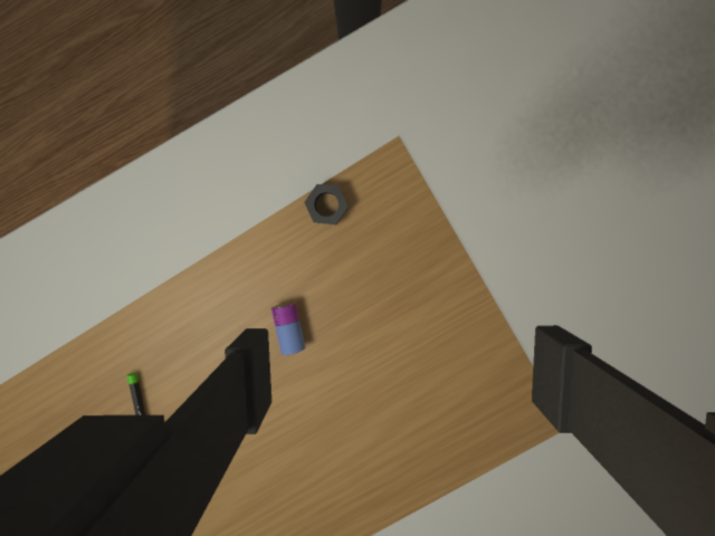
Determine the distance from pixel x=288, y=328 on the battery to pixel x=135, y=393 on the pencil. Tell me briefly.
Approximately 18.9 centimeters.
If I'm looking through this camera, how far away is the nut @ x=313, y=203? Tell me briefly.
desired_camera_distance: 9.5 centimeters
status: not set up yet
About 38.4 centimeters from the camera.
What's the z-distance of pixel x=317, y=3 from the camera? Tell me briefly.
Pixel x=317, y=3 sits about 118.7 centimeters away.
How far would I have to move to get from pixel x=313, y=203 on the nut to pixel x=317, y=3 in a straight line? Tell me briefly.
It comes to 110.2 centimeters.
